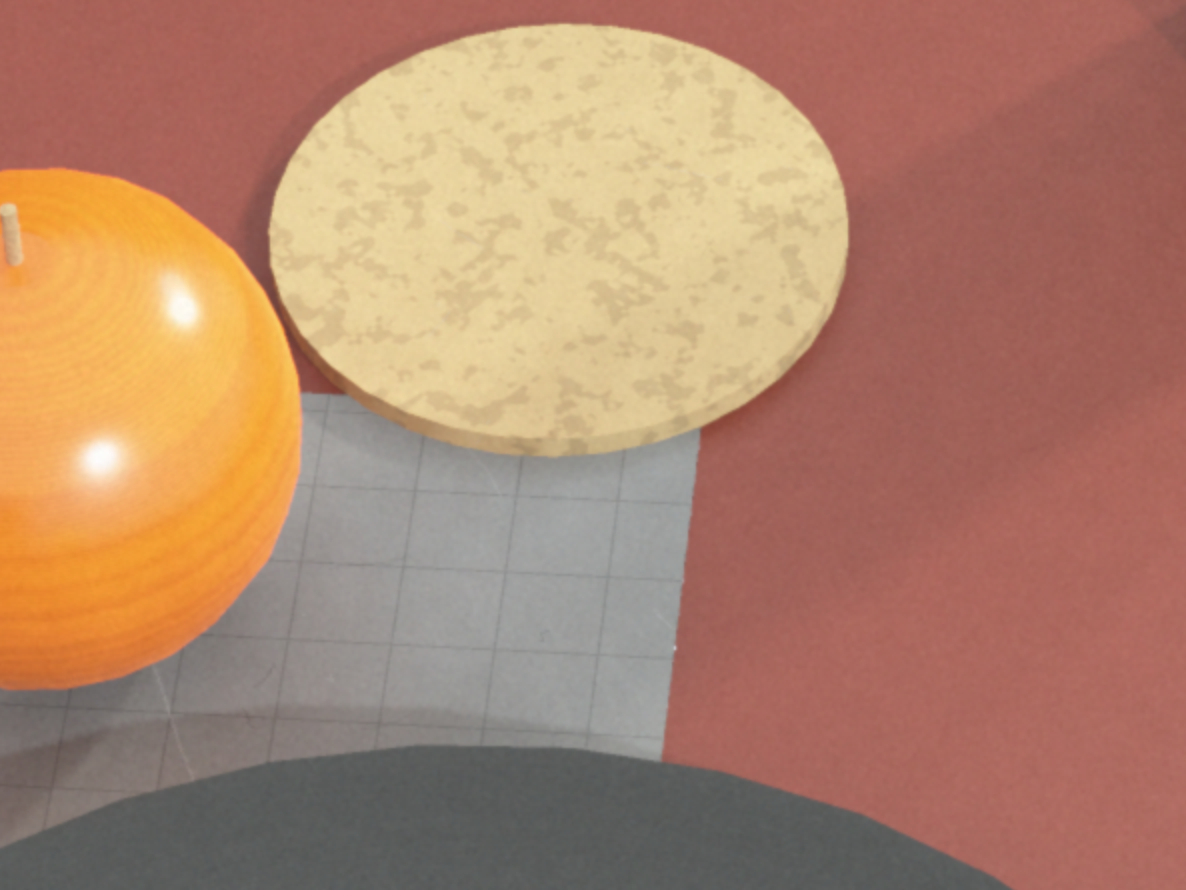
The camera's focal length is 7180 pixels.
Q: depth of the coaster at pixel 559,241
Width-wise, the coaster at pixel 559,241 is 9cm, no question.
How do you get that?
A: True size ≈ 9.0 cm (given)
Edges: (271, 240), (847, 240)
Apparent size = 847 - 271 = 576 px
Distance = focal length × true size / apparent size = 7180 × 9.0 / 576 = 112.2 cm
